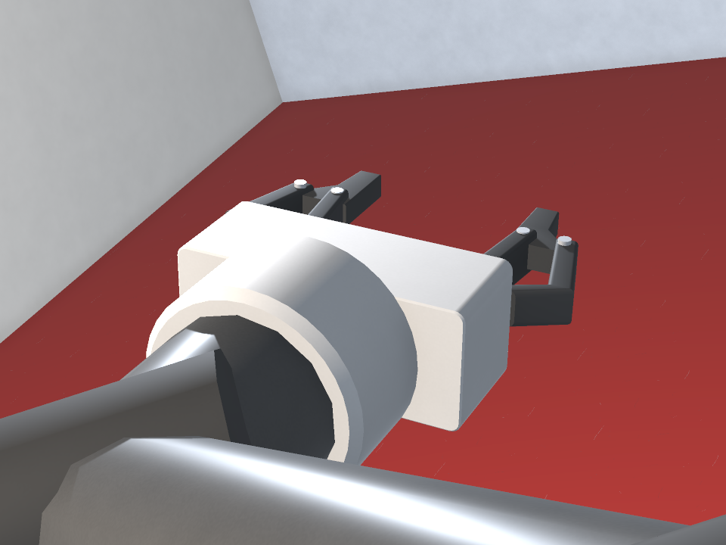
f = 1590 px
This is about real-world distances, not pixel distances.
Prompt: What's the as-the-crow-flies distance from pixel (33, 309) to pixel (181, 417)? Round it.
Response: I'd say 302 centimeters.

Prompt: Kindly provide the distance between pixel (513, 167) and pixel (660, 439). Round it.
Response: Around 114 centimeters.

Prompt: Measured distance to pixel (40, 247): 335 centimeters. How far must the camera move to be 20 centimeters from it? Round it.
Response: It works out to 315 centimeters.

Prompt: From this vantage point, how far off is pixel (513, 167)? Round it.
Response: That's 329 centimeters.

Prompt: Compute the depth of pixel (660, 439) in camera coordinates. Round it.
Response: Depth: 225 centimeters.

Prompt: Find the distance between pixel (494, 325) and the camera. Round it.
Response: The depth is 49 centimeters.

